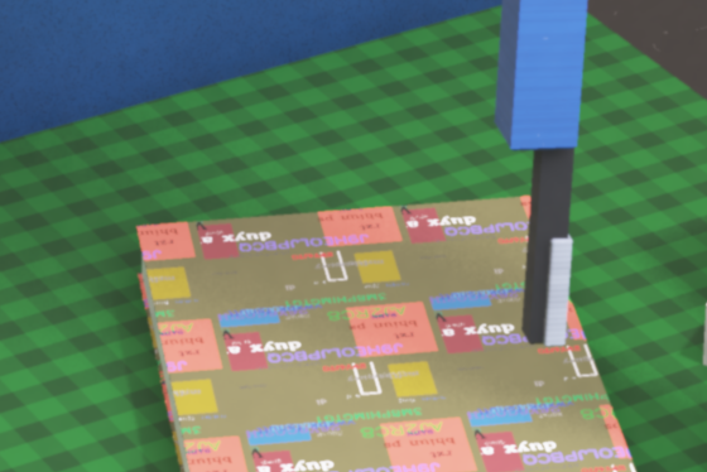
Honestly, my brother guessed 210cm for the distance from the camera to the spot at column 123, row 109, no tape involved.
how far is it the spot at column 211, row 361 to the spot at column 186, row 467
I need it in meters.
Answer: 0.05 meters
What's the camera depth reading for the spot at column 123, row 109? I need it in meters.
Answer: 1.89 meters
